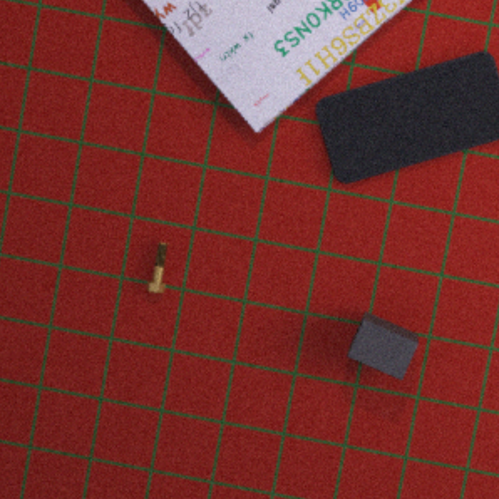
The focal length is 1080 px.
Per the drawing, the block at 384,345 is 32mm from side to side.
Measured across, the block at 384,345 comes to 32mm.
